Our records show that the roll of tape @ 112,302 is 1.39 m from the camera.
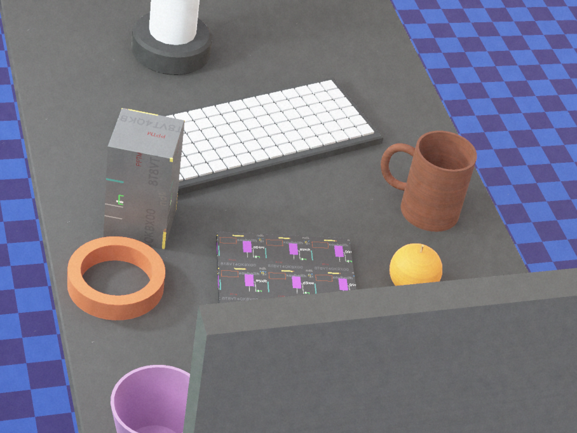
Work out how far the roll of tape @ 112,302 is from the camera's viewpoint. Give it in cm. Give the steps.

Distance ≈ 139.0 cm (from the question)
No estimate is needed, so the answer is 139.0 cm.
